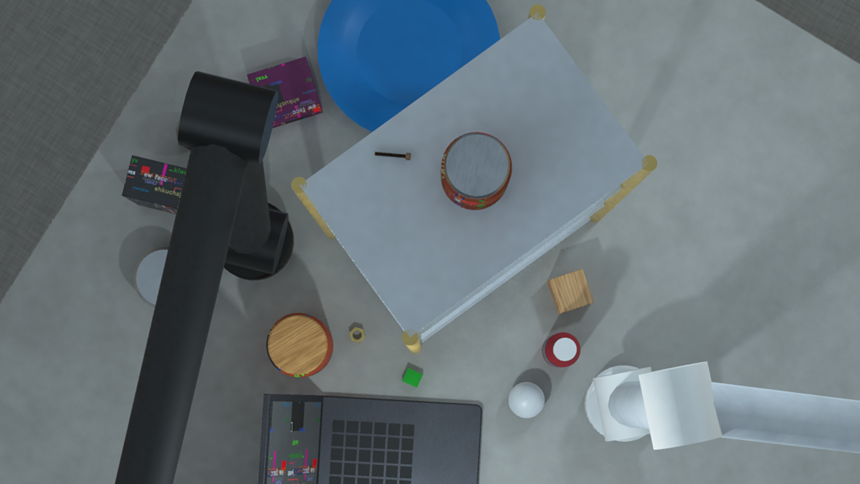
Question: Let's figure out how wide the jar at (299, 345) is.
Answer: Roughly 0.09m.

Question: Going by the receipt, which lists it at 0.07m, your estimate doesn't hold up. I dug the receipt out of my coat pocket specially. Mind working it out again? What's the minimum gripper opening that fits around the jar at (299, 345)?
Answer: 0.07m.

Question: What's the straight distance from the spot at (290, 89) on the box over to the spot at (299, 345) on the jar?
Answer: Roughly 0.28m.

